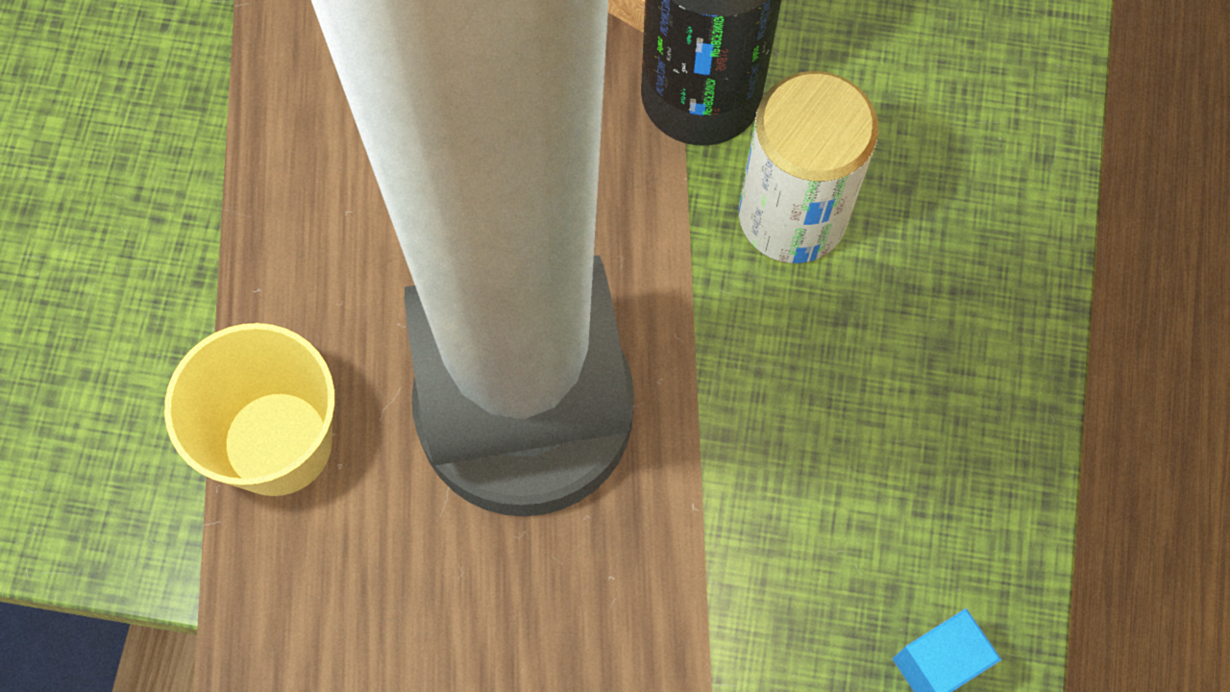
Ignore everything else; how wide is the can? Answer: 6.4 centimeters.
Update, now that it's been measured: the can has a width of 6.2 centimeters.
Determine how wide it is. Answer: 6.2 centimeters.
